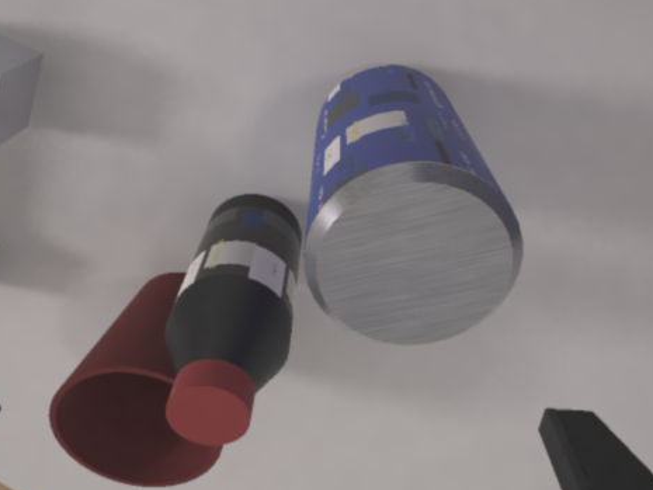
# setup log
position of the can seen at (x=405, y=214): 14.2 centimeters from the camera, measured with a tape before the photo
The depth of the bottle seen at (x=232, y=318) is 19 centimeters.
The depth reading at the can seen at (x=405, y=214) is 14.2 centimeters.
